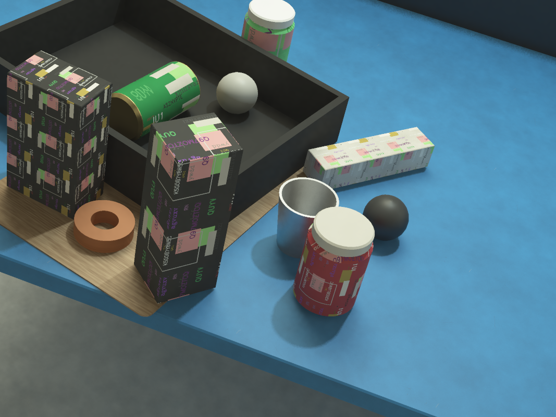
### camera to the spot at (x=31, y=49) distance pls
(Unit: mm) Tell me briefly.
Roughly 1345 mm.

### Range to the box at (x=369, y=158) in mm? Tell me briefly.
Looks like 1279 mm.

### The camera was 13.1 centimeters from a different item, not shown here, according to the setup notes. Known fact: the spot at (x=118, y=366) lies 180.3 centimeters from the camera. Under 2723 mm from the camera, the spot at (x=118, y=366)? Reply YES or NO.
YES

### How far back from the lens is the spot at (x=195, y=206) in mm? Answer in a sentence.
That's 998 mm.

